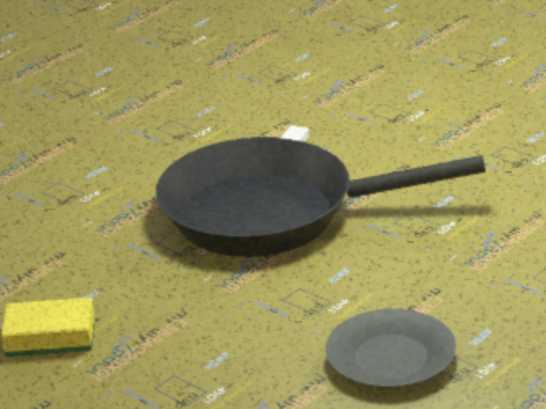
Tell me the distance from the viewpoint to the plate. 178 centimeters
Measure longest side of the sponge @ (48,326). 10 centimeters
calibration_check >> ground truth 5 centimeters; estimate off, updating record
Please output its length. 5 centimeters
